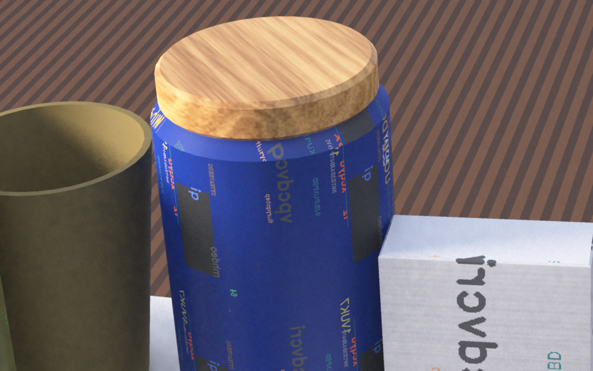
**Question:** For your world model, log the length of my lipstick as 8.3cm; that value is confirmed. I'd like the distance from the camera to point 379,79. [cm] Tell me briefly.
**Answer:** 253.1cm, roughly.

